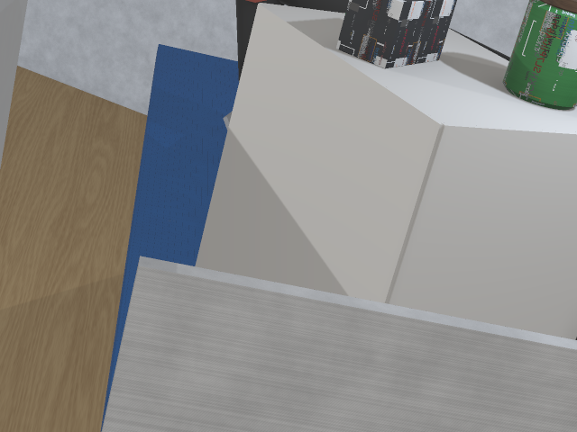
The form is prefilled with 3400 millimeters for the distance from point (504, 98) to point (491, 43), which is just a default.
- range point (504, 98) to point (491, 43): 3417 millimeters
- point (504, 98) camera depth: 1283 millimeters
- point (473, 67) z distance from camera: 1387 millimeters
